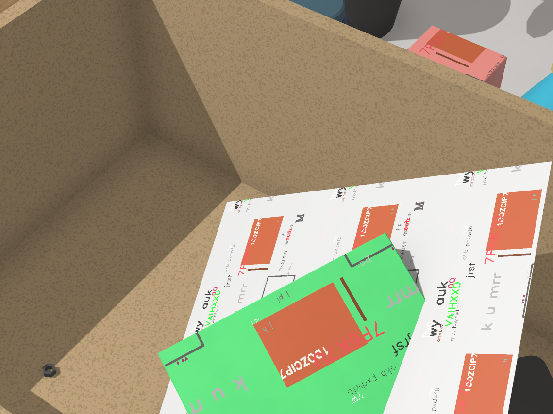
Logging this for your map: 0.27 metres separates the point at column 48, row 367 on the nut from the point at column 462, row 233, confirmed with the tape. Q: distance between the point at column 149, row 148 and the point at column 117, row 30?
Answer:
I get 0.108 metres.
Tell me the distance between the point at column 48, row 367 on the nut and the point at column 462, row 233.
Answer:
0.27 metres, going by the figure you gave.
